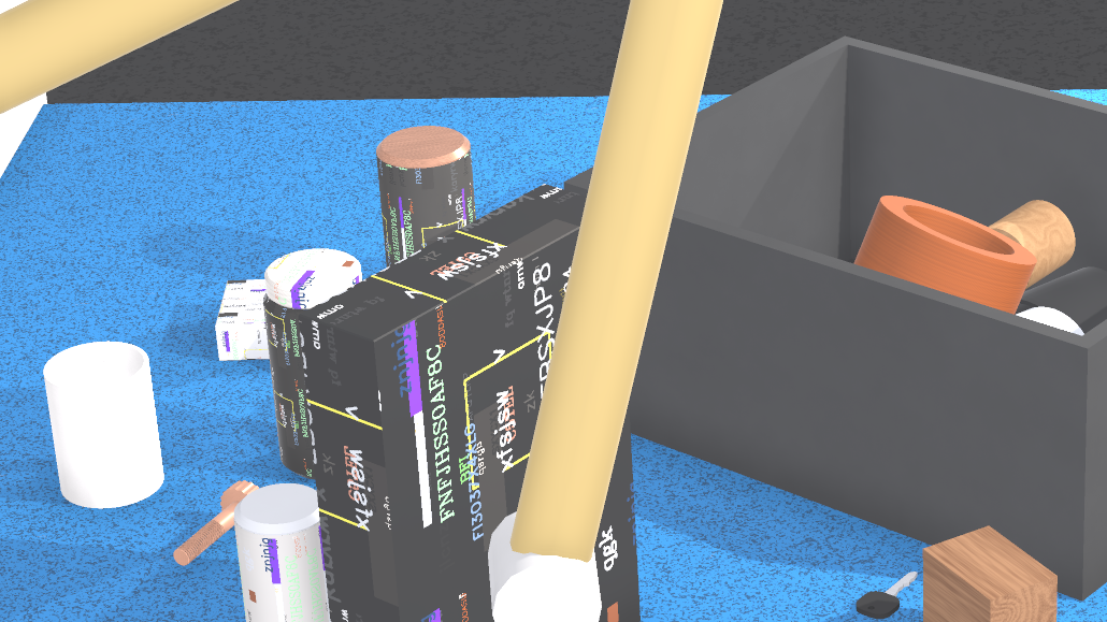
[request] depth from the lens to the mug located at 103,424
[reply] 6.7 feet.
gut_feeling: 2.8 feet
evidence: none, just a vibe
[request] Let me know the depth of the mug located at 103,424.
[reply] 6.7 feet.
